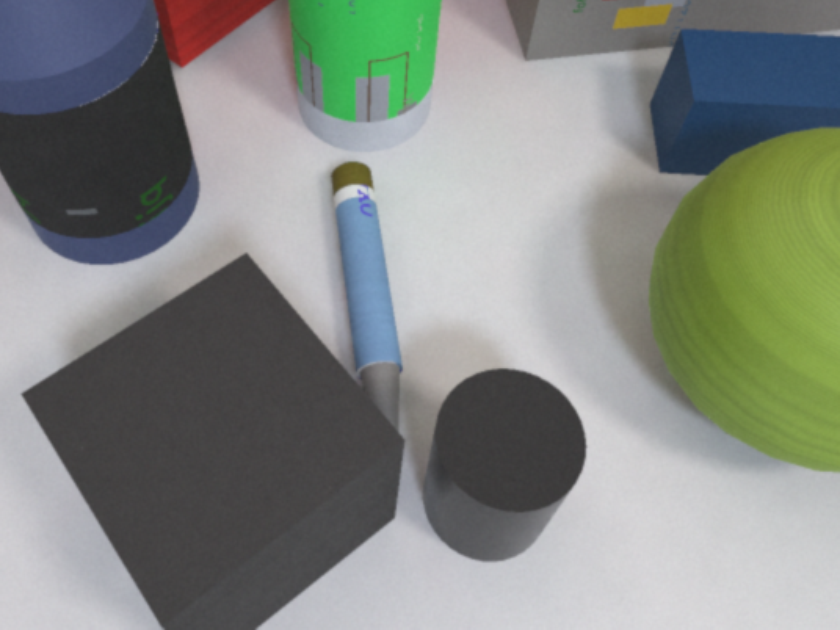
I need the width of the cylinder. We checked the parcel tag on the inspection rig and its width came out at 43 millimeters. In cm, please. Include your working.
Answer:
Depth ≈ 18.0 cm
Opposite edges: (436, 423), (560, 505)
Apparent span = √((560 − 436)² + (505 − 423)²) = 149 px
Focal length ≈ 850 px
True span = depth × apparent span ÷ focal length = 18.0 × 149 ÷ 850 = 3.2 cm
